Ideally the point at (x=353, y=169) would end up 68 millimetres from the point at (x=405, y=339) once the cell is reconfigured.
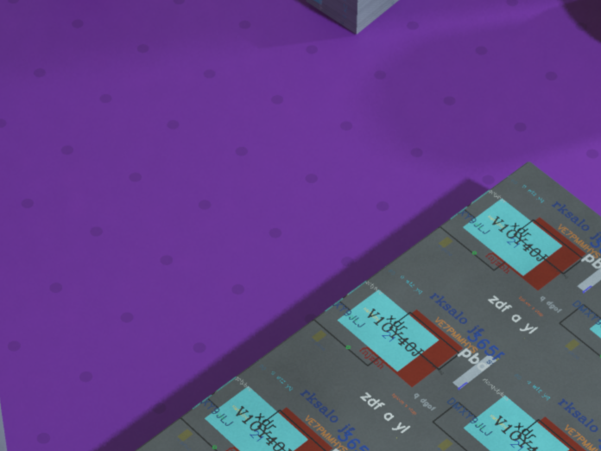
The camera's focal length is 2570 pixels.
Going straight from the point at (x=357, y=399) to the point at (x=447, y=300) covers 61 millimetres.
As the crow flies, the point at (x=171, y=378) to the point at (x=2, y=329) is 75 millimetres.
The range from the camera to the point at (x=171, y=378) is 1039 millimetres.
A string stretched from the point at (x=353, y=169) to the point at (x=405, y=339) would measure 120 millimetres.
